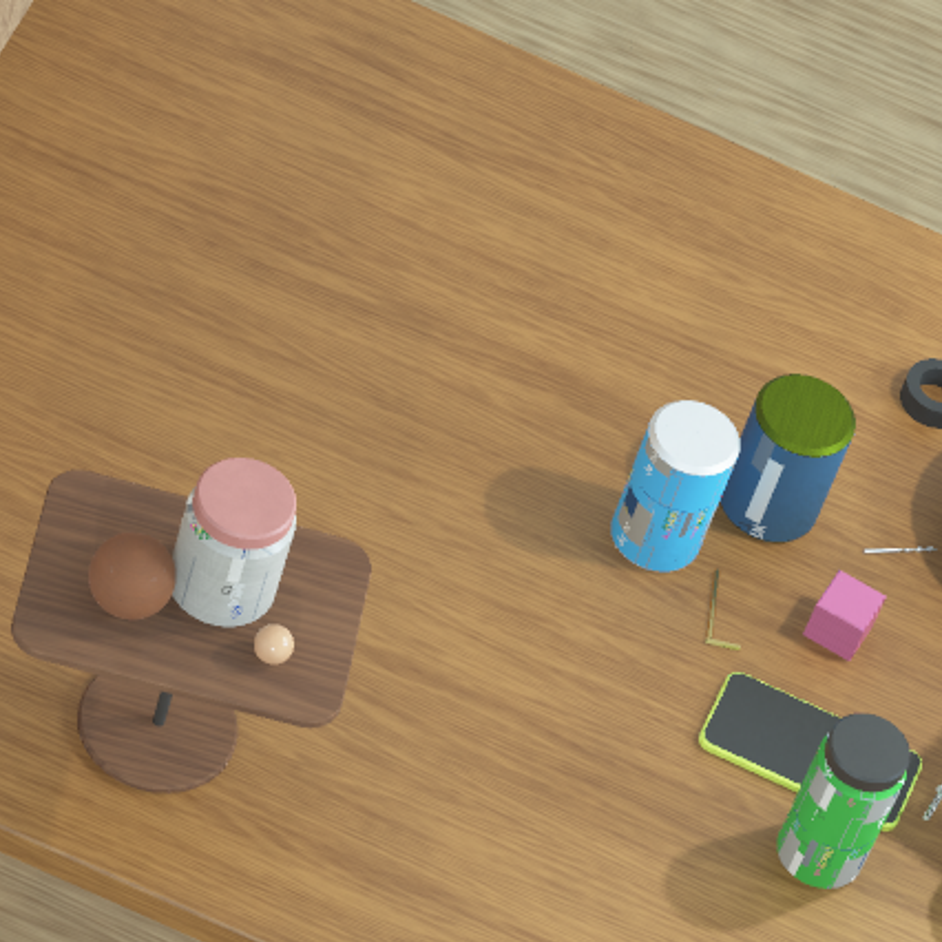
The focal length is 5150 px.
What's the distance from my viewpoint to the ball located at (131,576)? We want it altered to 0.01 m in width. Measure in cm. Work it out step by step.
Real size ≈ 5.5 cm
Endpoints: (89, 576), (175, 576)
Apparent size = 175 - 89 = 86 px
Distance = focal length * real size / apparent size = 5150 * 5.5 / 86 = 329.4 cm
